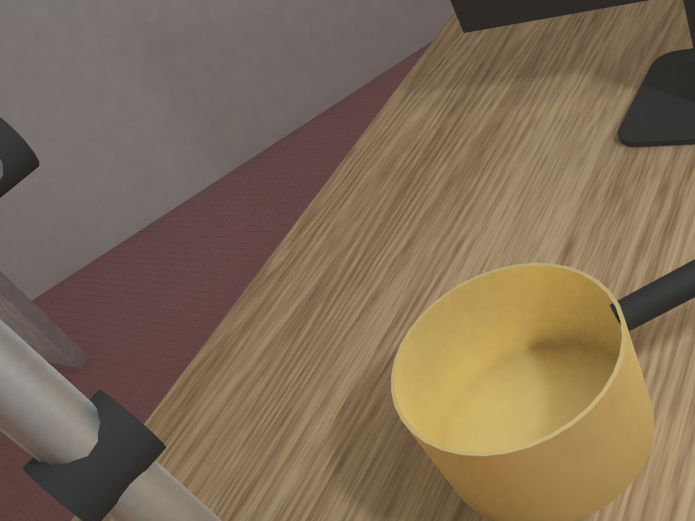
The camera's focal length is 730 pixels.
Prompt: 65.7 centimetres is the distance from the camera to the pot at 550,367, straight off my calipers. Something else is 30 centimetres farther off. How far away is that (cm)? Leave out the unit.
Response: 95.7

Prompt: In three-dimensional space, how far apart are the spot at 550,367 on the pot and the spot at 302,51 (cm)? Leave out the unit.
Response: 327.3

